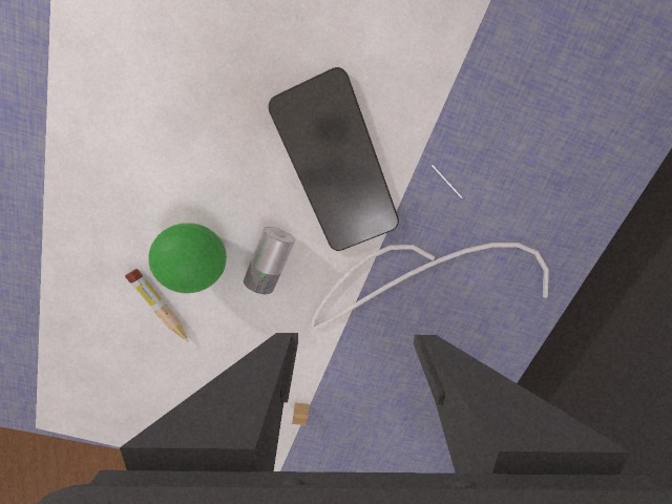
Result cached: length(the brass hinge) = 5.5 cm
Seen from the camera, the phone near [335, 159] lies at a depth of 28.9 cm.
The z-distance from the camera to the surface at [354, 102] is 27.2 cm.
